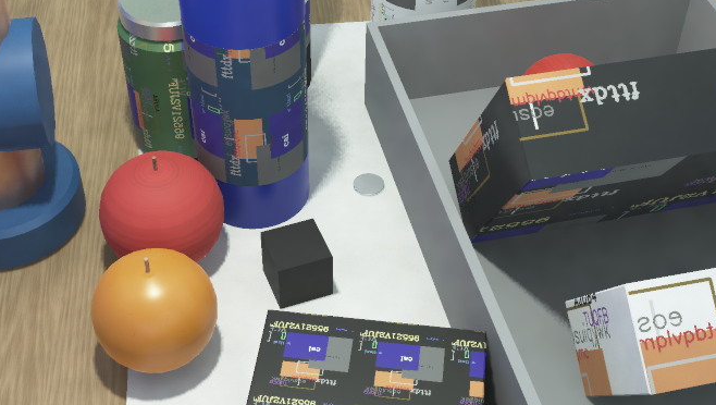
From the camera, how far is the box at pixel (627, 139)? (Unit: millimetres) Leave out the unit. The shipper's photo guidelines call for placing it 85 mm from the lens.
608

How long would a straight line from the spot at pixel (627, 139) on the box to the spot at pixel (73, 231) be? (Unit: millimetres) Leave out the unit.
369

